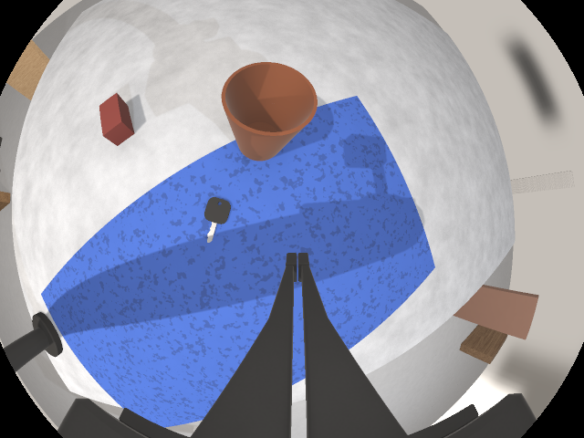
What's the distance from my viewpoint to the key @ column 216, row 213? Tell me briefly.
20.7 centimeters, roughly.

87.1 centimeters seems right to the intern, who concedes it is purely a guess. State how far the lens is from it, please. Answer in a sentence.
It's 20.7 centimeters away.

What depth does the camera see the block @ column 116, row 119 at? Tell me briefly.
Maybe 14.6 centimeters.

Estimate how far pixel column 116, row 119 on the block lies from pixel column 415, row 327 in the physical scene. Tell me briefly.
Around 56.5 centimeters.

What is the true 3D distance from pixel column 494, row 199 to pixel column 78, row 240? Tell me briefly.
Estimated: 98.7 centimeters.

